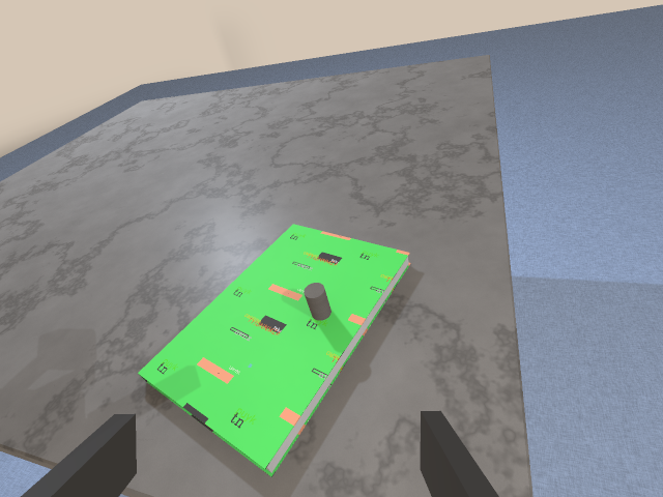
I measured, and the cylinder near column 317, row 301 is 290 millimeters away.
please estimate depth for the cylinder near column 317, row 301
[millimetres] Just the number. 290
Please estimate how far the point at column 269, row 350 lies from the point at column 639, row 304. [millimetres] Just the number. 1123
